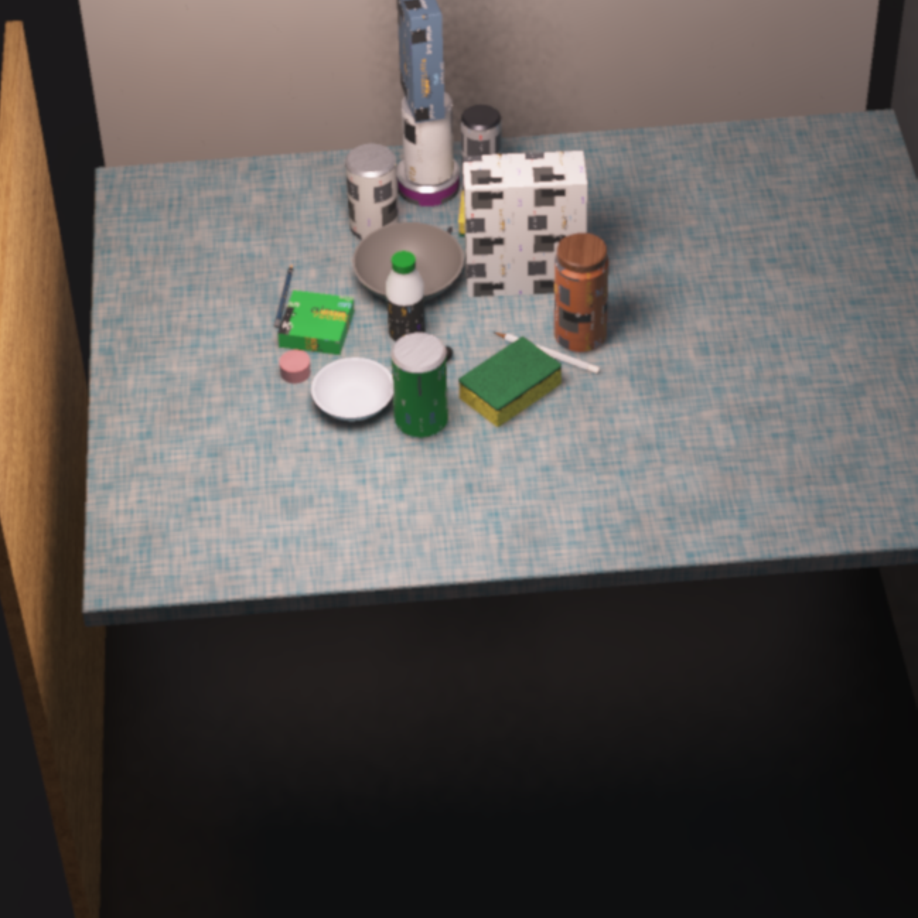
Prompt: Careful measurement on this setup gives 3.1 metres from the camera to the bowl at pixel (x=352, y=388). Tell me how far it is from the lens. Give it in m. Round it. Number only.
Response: 3.1

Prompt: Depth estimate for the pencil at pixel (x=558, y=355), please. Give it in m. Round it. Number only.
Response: 3.1

